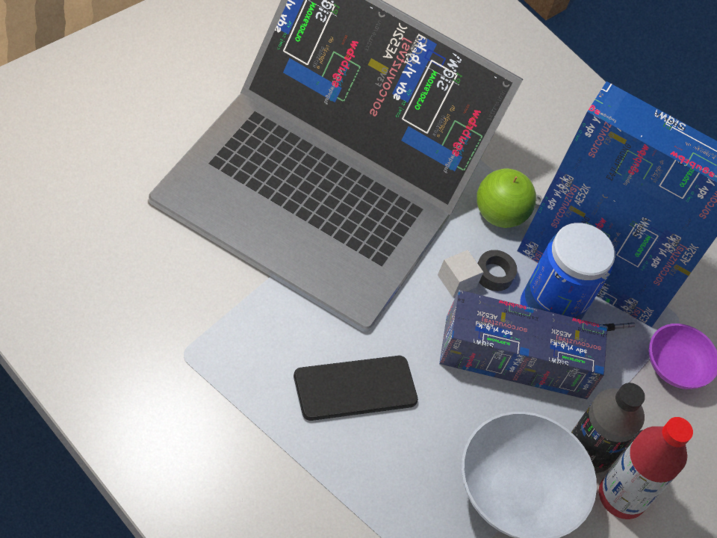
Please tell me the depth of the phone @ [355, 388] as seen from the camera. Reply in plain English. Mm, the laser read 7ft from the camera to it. The distance between the lens and the phone @ [355, 388] is 7ft.
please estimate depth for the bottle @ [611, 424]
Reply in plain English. The depth of the bottle @ [611, 424] is 6.6ft.
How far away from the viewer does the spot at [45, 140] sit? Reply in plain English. The depth of the spot at [45, 140] is 7.6ft.
